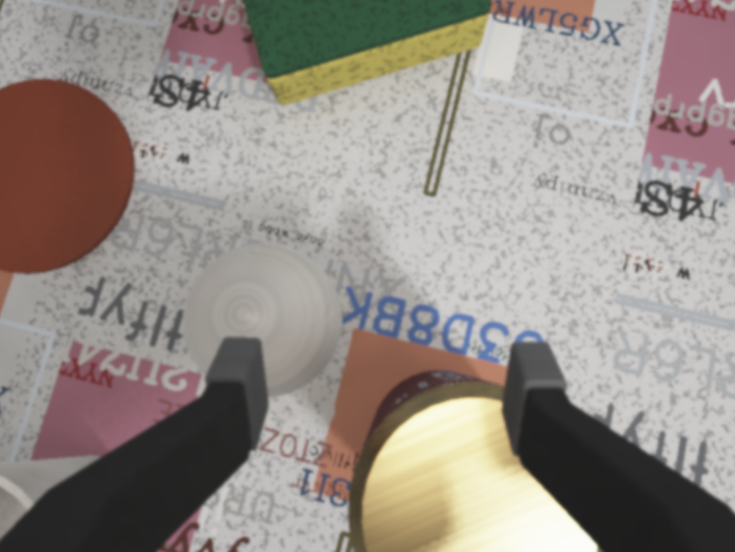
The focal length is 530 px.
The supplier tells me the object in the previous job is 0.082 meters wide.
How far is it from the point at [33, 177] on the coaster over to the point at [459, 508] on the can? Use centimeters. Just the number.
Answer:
26.8
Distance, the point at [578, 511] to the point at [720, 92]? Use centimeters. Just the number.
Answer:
25.9
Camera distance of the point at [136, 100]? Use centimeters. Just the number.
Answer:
28.6
